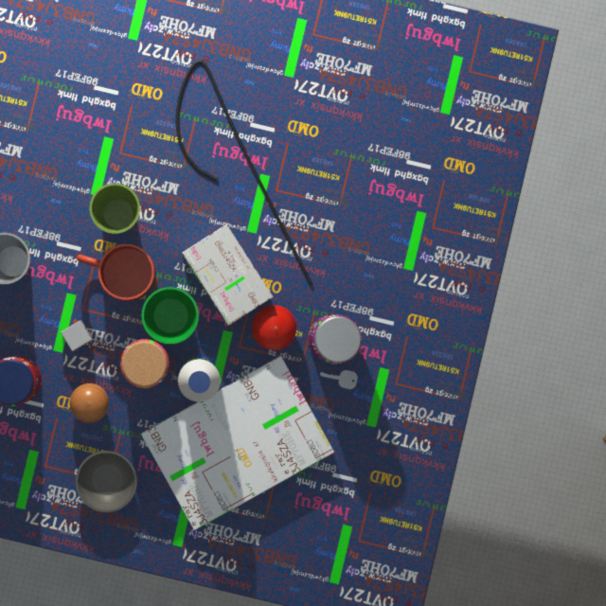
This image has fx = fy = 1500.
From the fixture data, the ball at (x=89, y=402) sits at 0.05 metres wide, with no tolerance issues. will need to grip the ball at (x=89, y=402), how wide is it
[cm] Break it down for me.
Physical size ≈ 5.0 cm (your figure)
Answer: 5.0 cm
